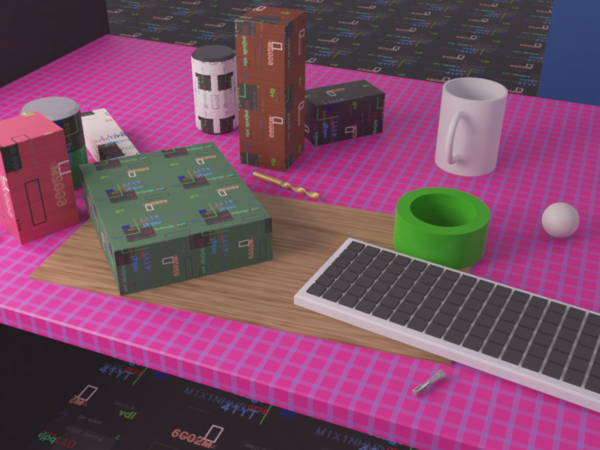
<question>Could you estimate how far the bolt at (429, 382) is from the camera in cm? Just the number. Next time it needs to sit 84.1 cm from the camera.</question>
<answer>70</answer>
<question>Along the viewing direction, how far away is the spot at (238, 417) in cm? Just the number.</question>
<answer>168.5</answer>
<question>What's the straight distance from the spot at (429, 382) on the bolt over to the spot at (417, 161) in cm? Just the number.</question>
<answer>46.2</answer>
